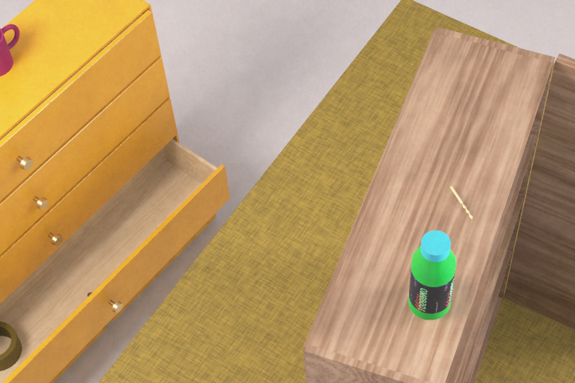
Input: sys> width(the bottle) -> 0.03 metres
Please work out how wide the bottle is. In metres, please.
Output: 0.03 metres
